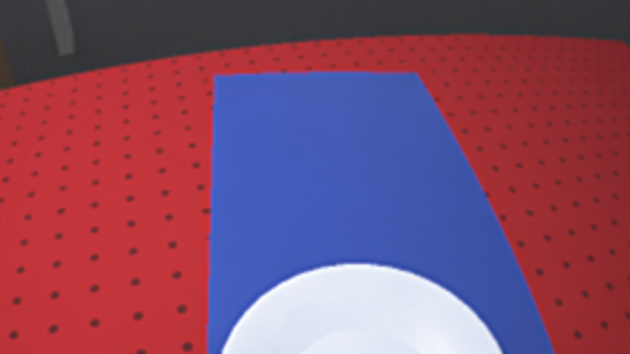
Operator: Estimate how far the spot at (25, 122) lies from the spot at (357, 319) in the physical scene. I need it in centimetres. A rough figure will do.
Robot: 37 cm.
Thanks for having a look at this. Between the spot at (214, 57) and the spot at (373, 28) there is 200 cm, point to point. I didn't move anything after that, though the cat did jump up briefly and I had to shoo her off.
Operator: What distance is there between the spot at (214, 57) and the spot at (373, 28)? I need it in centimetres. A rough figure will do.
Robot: 200 cm.
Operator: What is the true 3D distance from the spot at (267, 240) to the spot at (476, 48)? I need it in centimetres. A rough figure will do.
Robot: 41 cm.
